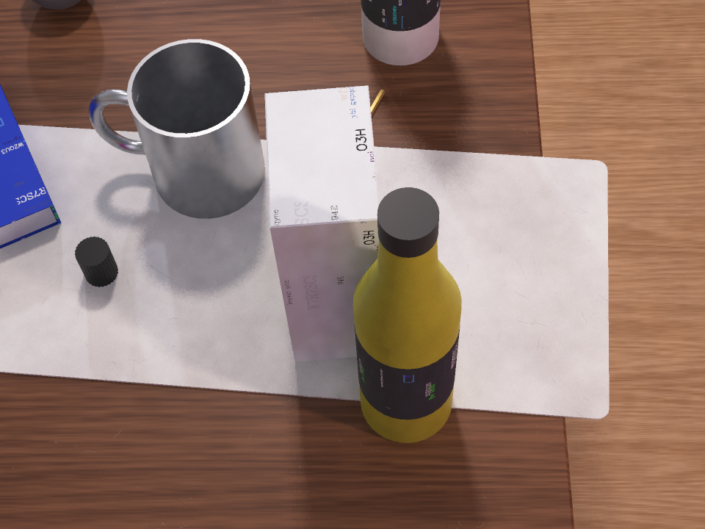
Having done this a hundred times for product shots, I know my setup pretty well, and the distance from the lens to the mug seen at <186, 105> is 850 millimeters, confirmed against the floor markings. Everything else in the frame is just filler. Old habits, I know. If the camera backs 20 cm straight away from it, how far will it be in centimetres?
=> 105
